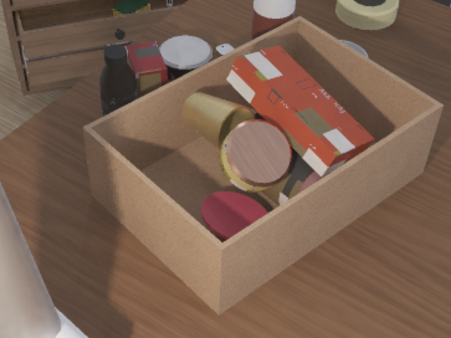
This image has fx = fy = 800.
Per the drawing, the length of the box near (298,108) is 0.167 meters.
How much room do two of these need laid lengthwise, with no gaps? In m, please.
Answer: 0.334 meters
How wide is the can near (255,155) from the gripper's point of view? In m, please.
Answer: 0.079 meters
